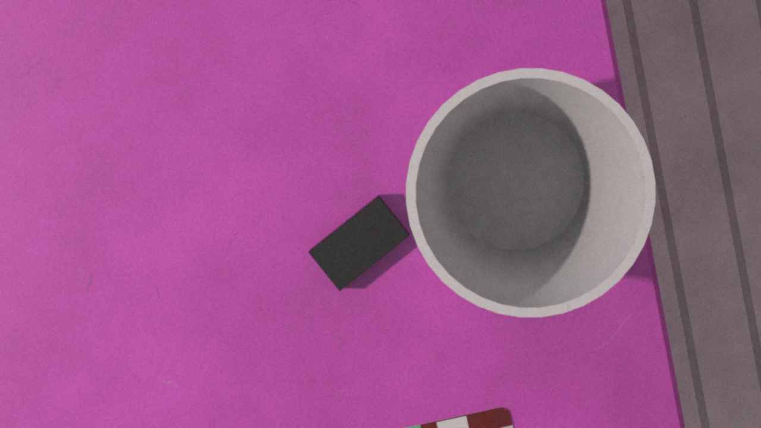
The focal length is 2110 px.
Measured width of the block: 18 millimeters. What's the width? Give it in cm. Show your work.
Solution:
Real size ≈ 1.8 cm (given)
There's nothing to calculate: the width is 1.8 cm.
